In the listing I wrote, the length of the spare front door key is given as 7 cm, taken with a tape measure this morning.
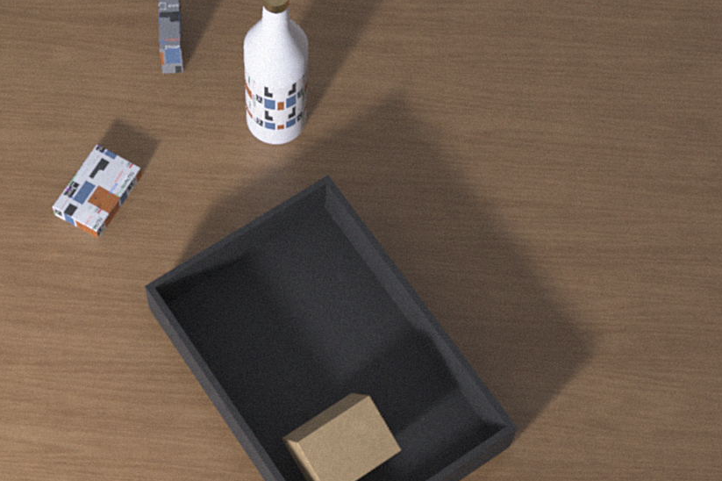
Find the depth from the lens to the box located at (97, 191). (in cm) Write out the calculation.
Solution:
True size ≈ 10.5 cm
Edge pixels: (73, 225), (120, 157)
Apparent size = √((120 - 73)² + (225 - 157)²) = 83 px
Focal length ≈ 1720 px
Distance from the camera = focal length · true size / apparent size = 1720 · 10.5 / 83 = 217.6 cm
